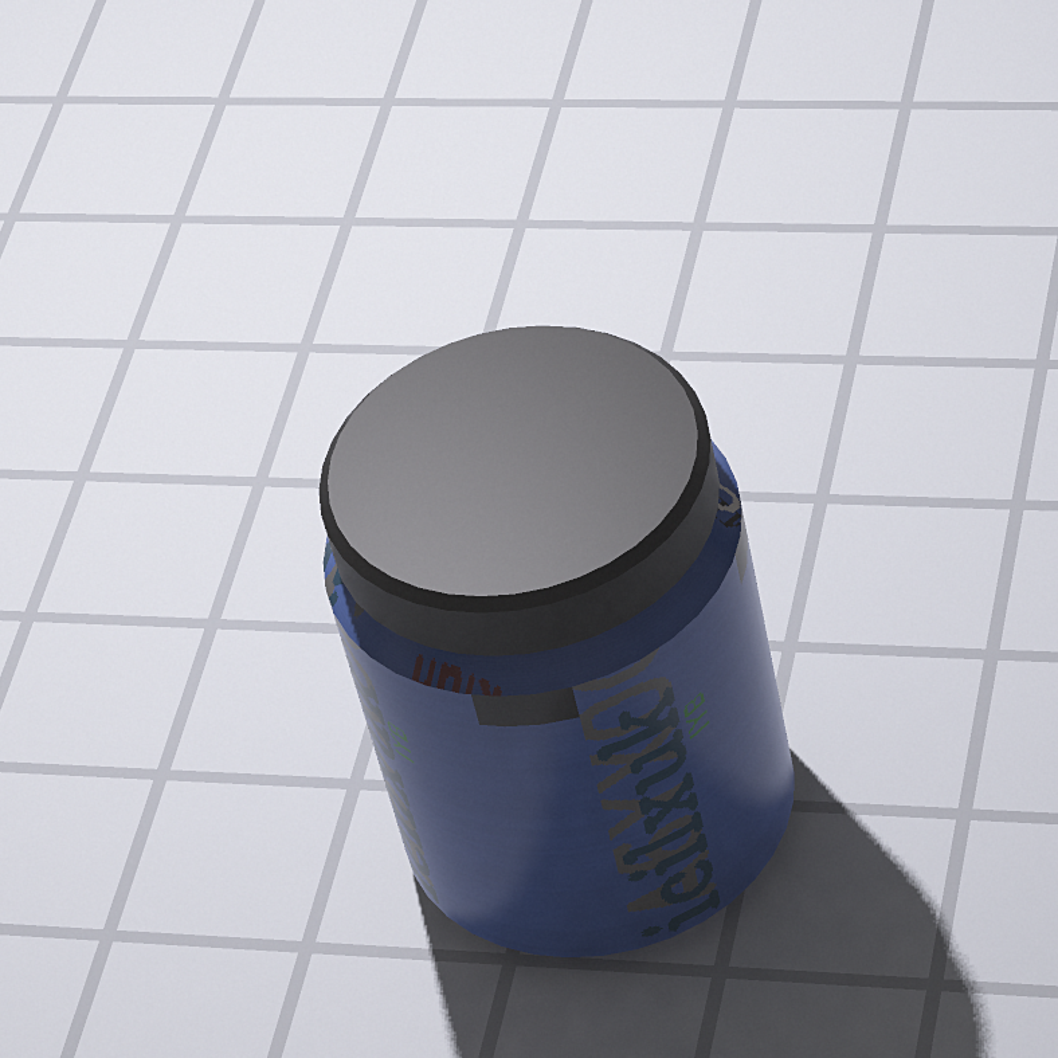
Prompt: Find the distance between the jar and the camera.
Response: 715 millimetres

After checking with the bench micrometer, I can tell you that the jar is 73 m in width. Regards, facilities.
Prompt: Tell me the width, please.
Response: About 73 millimetres, going by the photo. Is 73 m a typo?

